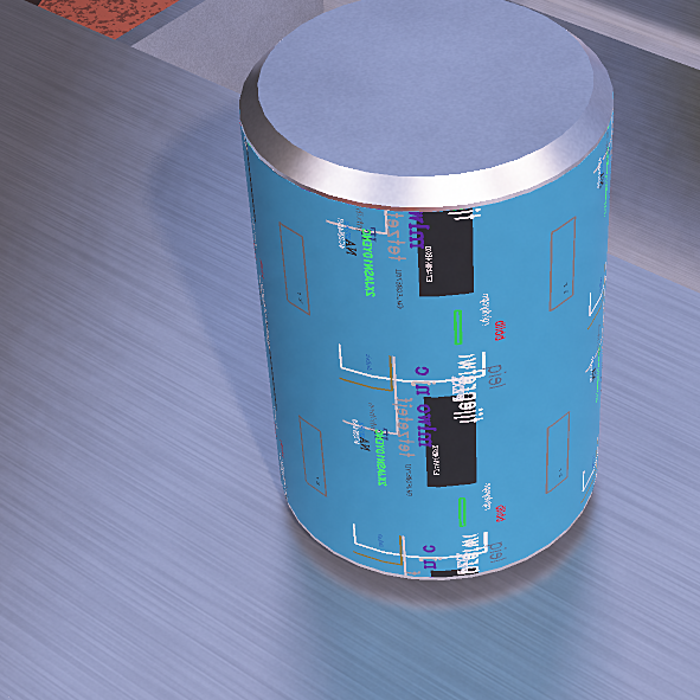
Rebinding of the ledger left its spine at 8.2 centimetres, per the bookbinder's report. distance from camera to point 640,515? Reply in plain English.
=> 40.9 centimetres, roughly.
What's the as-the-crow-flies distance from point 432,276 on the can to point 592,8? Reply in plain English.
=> They're about 33 centimetres apart.
